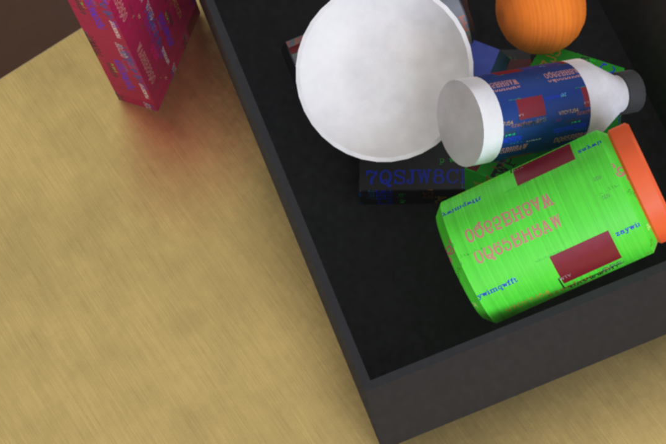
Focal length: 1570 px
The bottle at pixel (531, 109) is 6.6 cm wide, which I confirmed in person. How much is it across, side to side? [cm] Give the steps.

True size = 6.6 cm (given)
Answer: 6.6 cm
